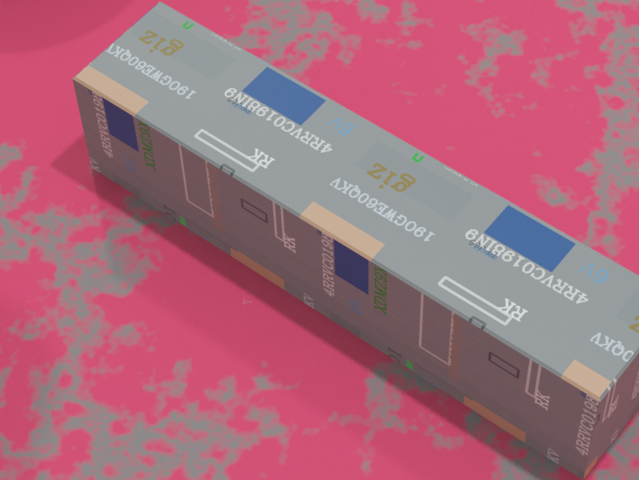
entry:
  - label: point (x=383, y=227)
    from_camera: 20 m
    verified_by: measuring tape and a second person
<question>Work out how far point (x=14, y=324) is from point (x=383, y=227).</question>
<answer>roughly 5 in</answer>
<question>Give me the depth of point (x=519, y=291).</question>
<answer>roughly 19 in</answer>
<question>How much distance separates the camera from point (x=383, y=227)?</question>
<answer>It looks closer to 19.6 in, so I'd double-check that 20 m.</answer>
